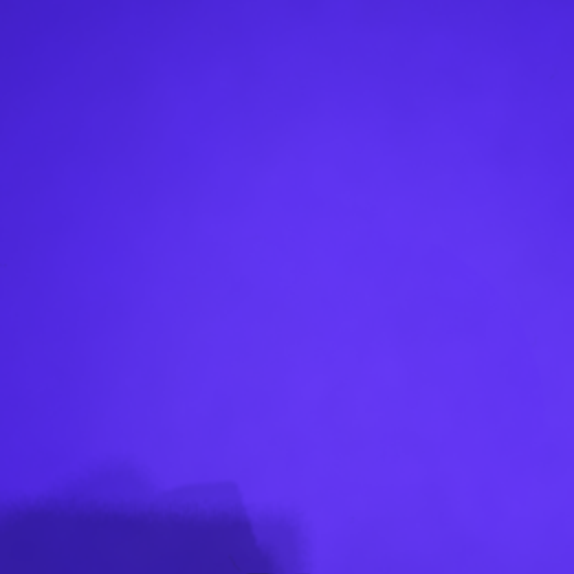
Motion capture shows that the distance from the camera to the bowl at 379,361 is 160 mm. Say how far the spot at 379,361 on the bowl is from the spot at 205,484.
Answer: 48 mm
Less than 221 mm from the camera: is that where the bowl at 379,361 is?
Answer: Yes
